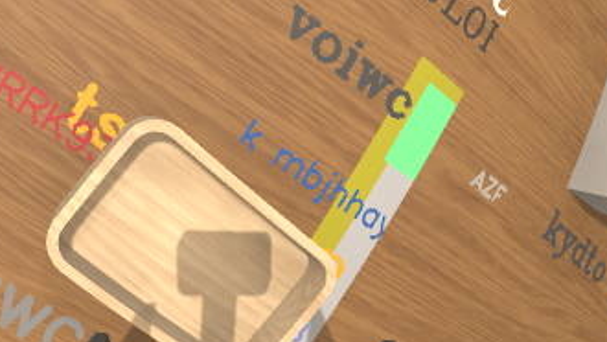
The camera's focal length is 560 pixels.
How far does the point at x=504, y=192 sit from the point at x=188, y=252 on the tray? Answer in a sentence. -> Measured in 3D, the distance from the point at x=188, y=252 on the tray to the point at x=504, y=192 is 7.6 in.
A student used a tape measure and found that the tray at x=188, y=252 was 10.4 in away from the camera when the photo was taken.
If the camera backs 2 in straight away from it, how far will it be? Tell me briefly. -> It works out to 12.4 in.
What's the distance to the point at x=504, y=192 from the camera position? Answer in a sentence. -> The distance between the lens and the point at x=504, y=192 is 13.1 in.
